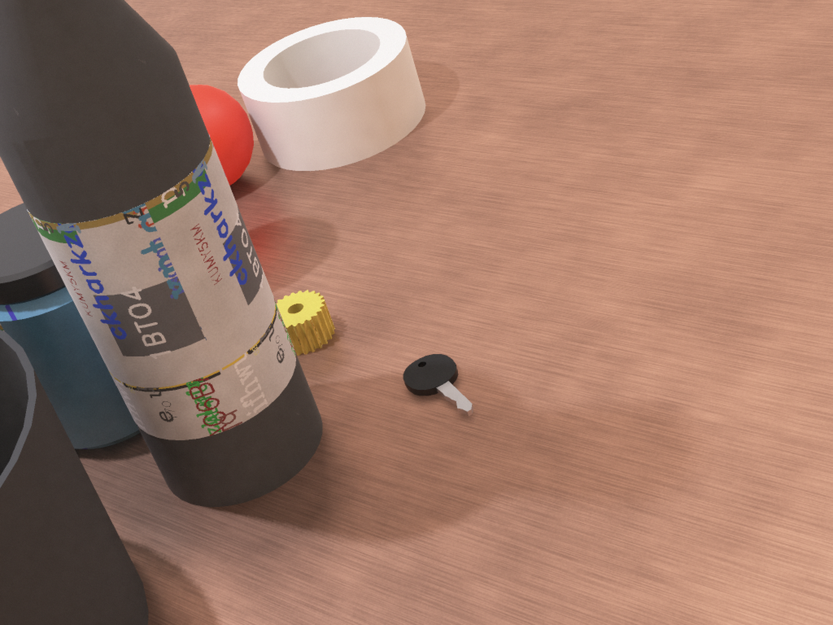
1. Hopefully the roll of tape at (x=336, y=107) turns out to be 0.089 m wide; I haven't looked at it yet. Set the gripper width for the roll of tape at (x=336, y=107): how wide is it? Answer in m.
The roll of tape at (x=336, y=107) measures 0.106 m across.
